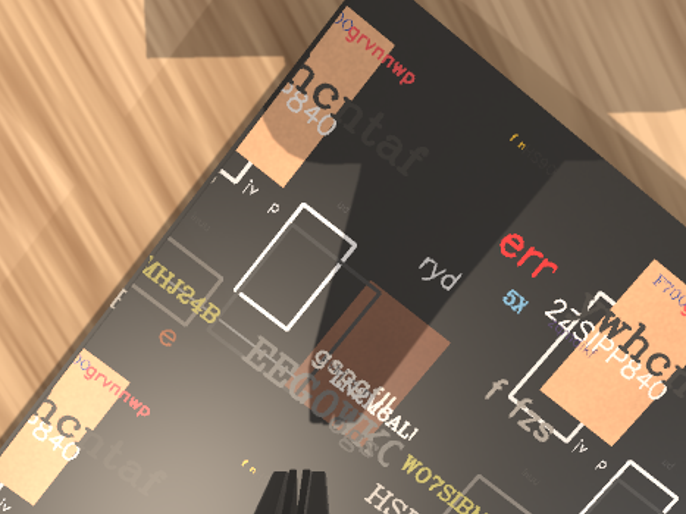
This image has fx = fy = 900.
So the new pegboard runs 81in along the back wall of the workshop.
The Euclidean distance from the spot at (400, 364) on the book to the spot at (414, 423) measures 0.5in.
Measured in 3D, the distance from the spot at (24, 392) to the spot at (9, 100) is 2.3in.
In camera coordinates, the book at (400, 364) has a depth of 6.6in.
